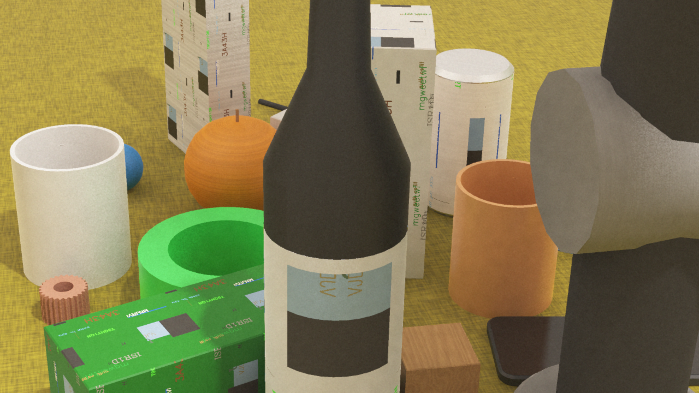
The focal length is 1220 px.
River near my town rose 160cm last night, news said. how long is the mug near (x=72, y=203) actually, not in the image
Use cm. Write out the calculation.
Depth ≈ 86.7 cm
Edges: (65, 125), (75, 276)
Size in pixels = sqrt((75 - 65)^2 + (276 - 125)^2) = 151 px
Physical size = depth * size in pixels / focal length = 86.7 * 151 / 1220 = 10.7 cm
